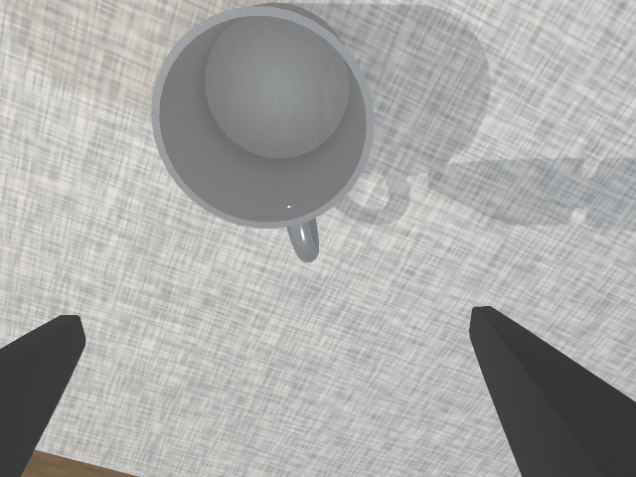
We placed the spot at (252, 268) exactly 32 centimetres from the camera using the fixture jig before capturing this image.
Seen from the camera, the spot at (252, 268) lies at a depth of 32 centimetres.
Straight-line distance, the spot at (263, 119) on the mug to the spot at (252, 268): 10 centimetres.
